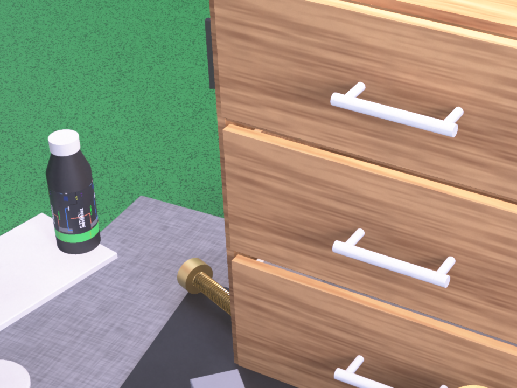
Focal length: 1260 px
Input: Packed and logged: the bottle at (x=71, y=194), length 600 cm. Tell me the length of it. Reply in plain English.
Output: About 13 cm, going by the photo. Is 600 cm a typo?
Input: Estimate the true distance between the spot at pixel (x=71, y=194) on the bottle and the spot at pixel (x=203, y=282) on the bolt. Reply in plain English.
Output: The distance is about 22 cm.
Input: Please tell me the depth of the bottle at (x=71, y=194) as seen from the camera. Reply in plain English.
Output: 126 cm from the camera.
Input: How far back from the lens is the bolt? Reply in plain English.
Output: Approximately 142 cm.
